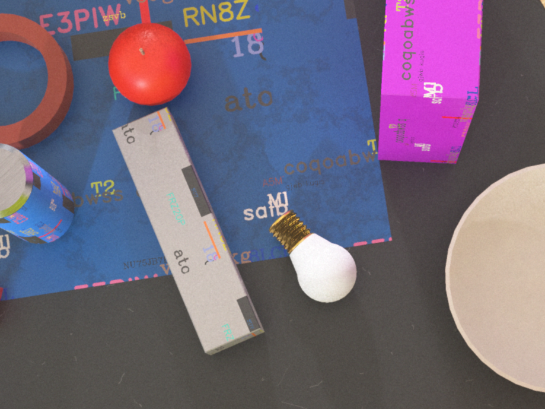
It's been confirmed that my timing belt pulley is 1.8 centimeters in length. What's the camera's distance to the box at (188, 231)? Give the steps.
Physical size ≈ 18.8 cm
Edge pixels: (140, 118), (235, 344)
Apparent size = √((235 − 140)² + (344 − 118)²) = 245 px
Focal length ≈ 1270 px
Distance = focal length × physical size ÷ apparent size = 1270 × 18.8 ÷ 245 = 97.5 cm
